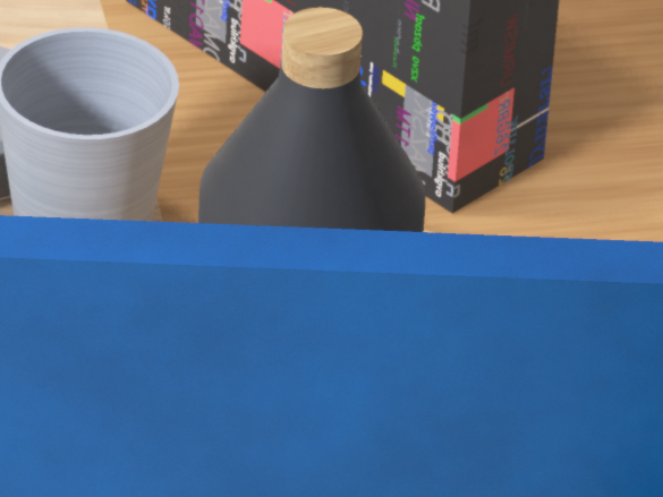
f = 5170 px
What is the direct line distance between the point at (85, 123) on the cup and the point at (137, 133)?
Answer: 0.08 m.
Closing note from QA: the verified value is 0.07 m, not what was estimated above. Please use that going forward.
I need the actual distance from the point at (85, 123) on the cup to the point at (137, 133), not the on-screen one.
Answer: 0.07 m.
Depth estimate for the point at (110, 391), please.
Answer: 1.33 m.
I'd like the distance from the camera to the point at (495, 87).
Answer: 1.99 m.
